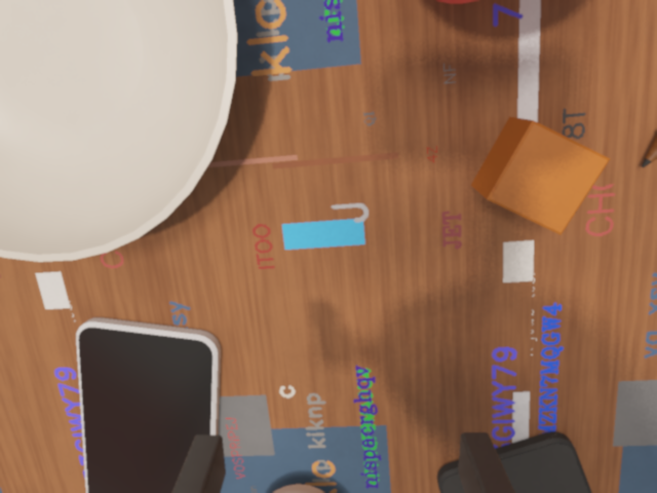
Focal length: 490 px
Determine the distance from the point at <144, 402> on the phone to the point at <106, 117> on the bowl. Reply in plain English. From the point at <144, 402> on the phone to the point at <106, 117> on the bowl it is 141 millimeters.
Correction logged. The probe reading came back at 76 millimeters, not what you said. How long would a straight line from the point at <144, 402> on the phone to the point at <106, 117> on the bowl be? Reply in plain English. The vector from the point at <144, 402> on the phone to the point at <106, 117> on the bowl has a length of 76 millimeters.
